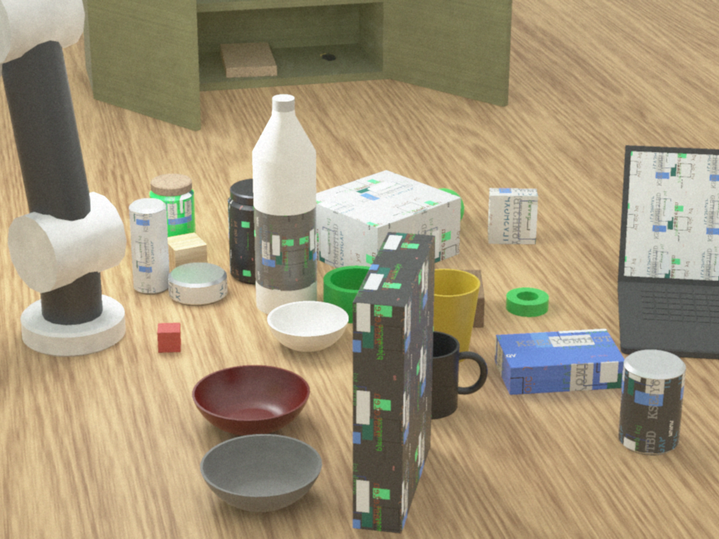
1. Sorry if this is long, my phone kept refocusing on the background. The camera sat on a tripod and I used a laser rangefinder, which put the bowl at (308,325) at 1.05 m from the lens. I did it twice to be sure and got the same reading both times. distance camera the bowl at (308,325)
No need to estimate: it's 1.05 m.
